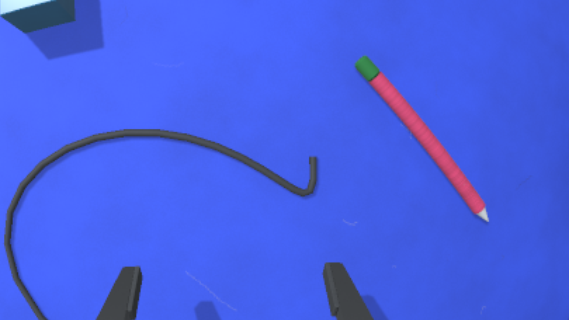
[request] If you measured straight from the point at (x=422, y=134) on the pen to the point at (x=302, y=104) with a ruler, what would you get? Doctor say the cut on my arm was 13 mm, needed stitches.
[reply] ~61 mm
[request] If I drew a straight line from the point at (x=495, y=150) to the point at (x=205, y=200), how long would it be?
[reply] ~159 mm
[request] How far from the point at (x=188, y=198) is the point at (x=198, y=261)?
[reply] ~30 mm
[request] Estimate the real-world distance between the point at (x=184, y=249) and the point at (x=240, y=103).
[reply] ~72 mm
